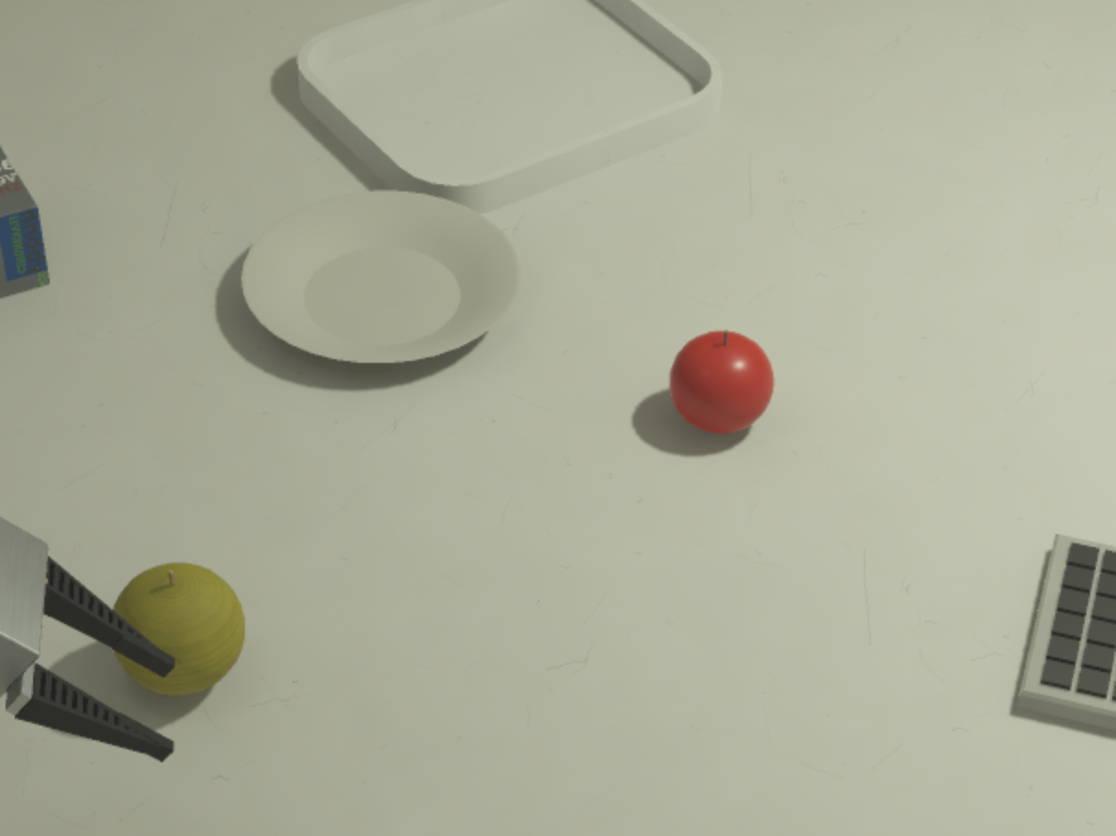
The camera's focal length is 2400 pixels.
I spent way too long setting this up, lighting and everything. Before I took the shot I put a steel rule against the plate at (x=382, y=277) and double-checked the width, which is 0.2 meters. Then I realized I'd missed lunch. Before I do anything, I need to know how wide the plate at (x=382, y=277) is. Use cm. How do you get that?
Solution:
True size ≈ 20.0 cm (from the question)
So the width is 20.0 cm.
